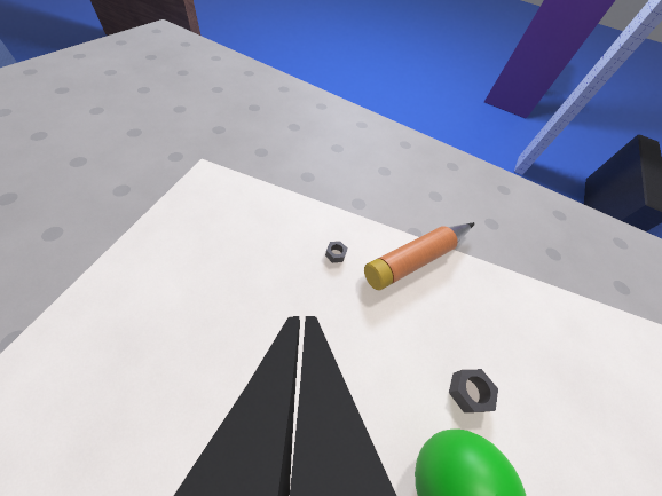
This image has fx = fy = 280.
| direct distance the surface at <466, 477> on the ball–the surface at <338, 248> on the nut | 12.9 cm |
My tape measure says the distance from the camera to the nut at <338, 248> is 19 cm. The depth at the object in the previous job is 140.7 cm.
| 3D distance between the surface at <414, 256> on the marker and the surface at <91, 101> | 31.1 cm |
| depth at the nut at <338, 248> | 19 cm |
